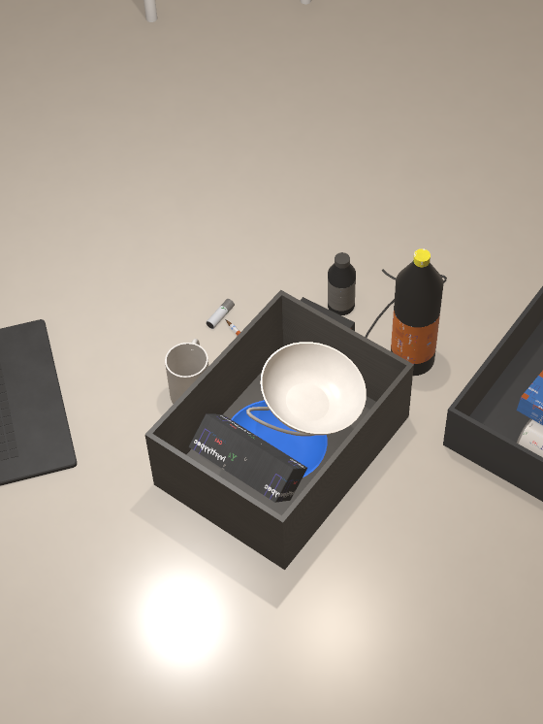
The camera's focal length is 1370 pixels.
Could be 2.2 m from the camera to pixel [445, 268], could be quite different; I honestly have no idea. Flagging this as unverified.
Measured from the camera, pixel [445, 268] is 2.82 m away.
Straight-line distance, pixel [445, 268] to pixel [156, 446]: 0.78 m.
